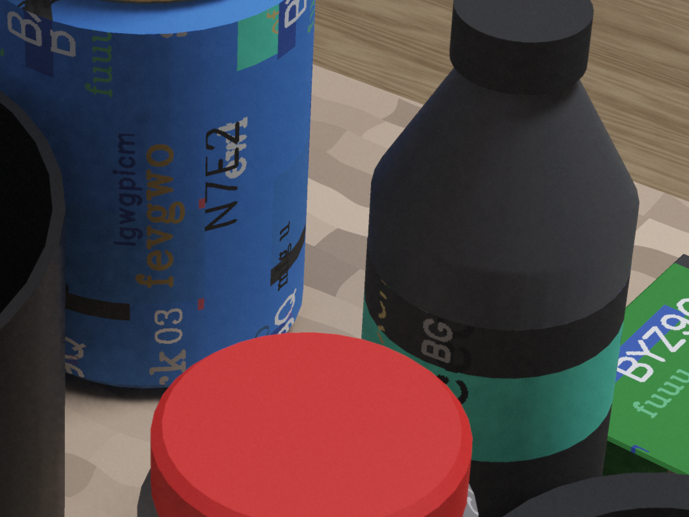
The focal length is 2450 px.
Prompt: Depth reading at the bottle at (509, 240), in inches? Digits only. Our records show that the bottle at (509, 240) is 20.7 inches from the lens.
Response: 20.7

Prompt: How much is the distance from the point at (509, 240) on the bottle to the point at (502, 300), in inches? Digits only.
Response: 0.6

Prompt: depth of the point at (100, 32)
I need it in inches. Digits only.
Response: 23.2

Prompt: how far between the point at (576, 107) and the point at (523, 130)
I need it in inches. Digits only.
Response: 0.6

